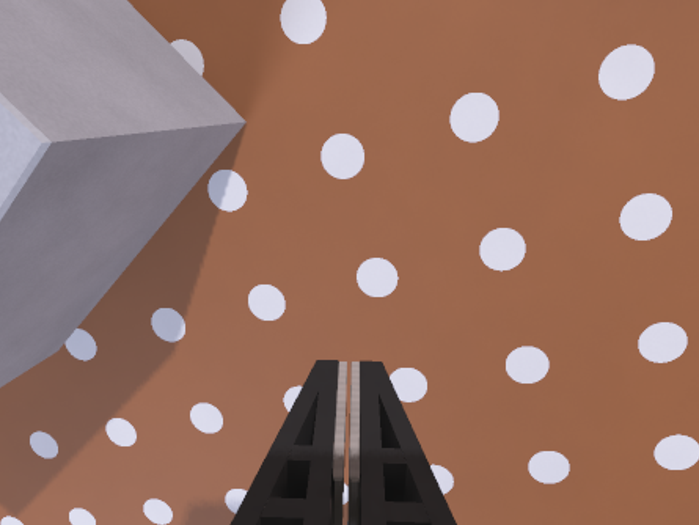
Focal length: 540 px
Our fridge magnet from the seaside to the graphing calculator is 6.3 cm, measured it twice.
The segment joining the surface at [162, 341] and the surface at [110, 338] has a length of 2.2 cm.
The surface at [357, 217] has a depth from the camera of 17.1 cm.
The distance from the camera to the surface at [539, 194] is 16 cm.
